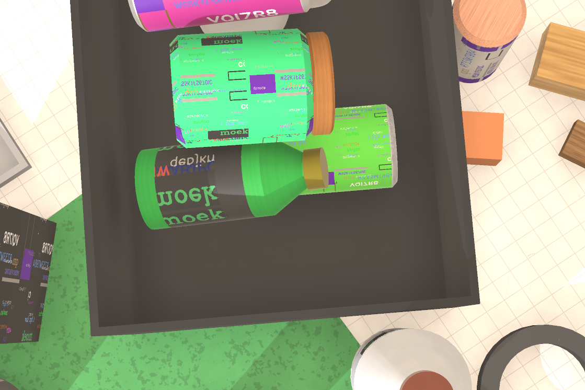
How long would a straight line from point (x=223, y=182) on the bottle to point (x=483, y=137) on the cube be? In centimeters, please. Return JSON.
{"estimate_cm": 22}
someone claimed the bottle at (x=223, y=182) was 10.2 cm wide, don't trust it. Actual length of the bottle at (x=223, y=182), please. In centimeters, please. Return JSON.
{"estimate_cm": 13.9}
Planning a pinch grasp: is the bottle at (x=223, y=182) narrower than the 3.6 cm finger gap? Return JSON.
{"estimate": false}
